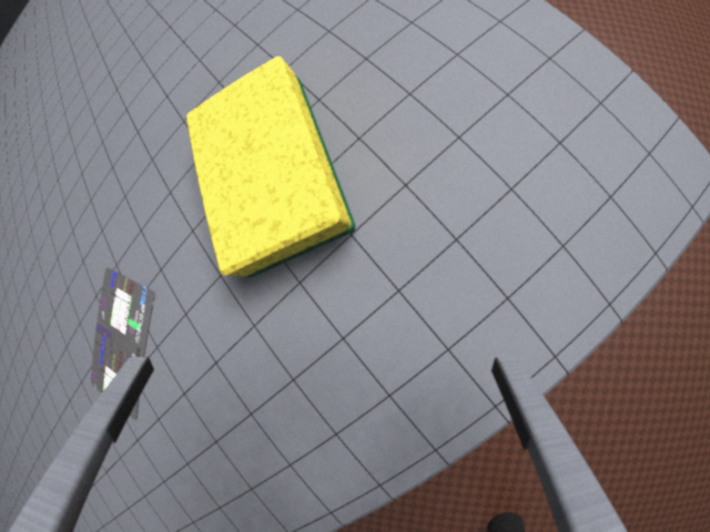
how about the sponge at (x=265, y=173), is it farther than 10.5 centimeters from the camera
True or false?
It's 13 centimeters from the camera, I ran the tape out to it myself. true
